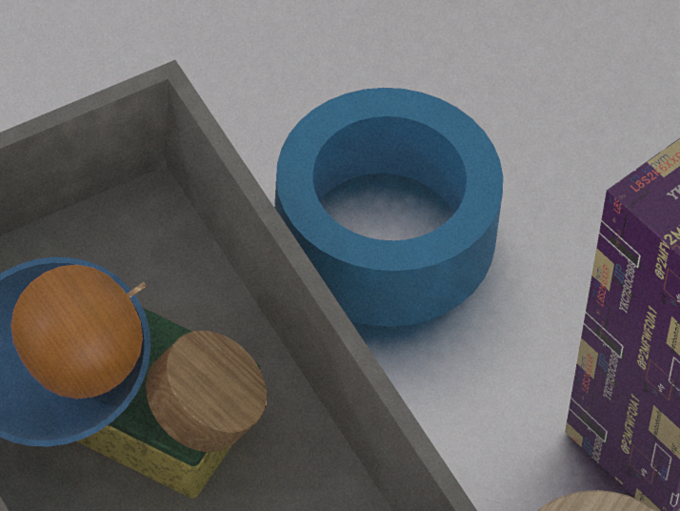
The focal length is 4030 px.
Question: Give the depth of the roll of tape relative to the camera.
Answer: ~2.03 m.

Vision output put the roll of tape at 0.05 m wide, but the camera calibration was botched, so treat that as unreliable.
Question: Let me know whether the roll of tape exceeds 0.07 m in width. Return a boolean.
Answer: True

